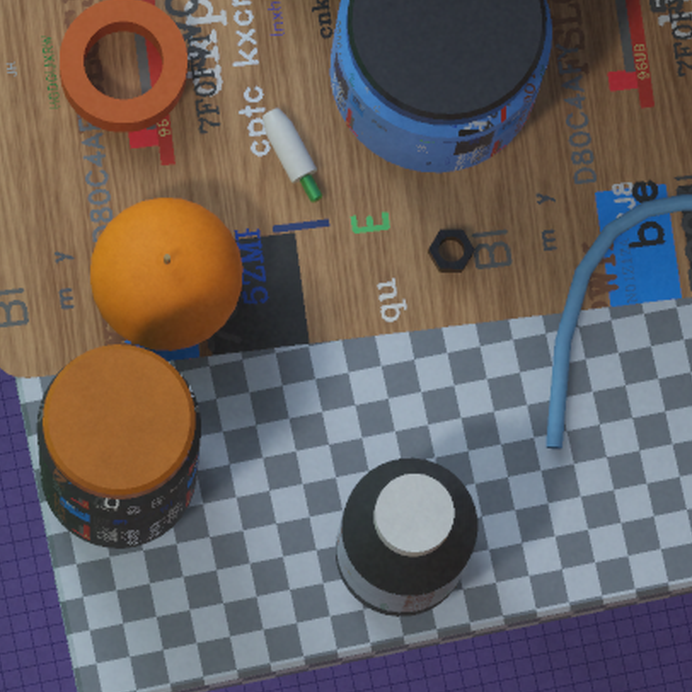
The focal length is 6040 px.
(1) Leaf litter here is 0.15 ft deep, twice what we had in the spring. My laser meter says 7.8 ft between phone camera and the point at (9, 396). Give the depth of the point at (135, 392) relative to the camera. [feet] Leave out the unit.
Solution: 5.6
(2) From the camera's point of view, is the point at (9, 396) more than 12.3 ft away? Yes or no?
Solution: no
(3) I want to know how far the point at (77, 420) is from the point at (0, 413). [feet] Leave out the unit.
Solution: 2.2
